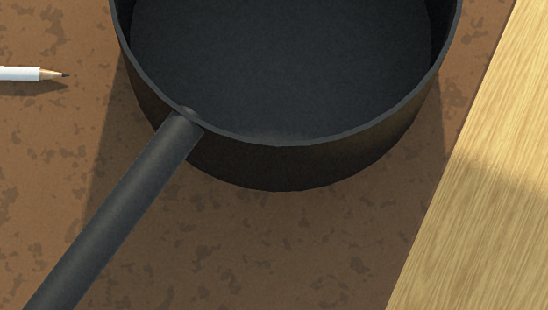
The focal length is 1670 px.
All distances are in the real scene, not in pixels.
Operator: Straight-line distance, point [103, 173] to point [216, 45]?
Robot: Roughly 0.107m.
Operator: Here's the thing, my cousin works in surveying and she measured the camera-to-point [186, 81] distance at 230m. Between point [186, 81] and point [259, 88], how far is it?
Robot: roughly 0.046m
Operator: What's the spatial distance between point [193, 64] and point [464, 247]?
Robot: Around 0.788m, point to point.
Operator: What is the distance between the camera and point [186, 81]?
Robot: I think there's been a mix-up: it looks like 1.03m, not 230m.
